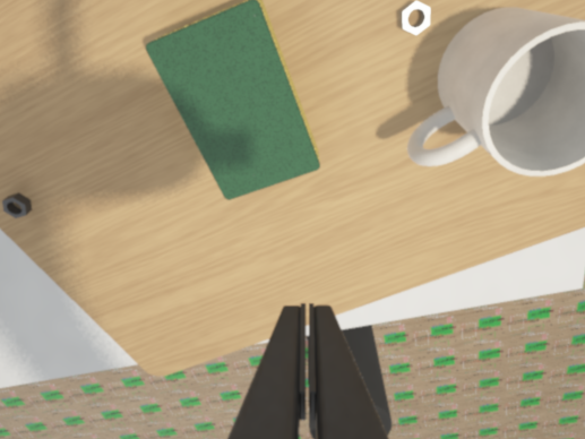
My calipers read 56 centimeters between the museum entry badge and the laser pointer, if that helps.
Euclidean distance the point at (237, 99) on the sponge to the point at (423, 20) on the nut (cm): 12.4
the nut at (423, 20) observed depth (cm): 25.4
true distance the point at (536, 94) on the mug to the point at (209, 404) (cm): 201.5
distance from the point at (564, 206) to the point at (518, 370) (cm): 184.2
